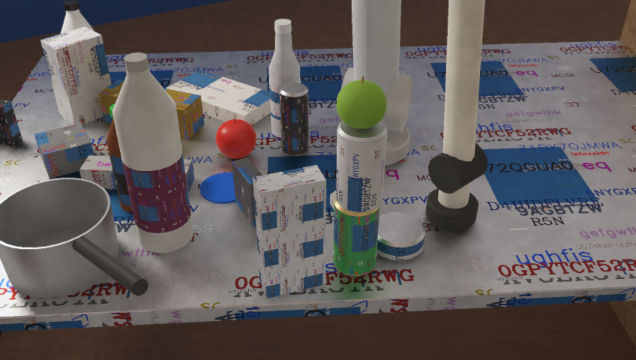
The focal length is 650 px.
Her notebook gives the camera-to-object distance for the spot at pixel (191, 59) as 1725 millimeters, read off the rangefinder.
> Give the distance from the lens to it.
1725 millimeters
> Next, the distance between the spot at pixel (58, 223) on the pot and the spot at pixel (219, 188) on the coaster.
291 millimeters
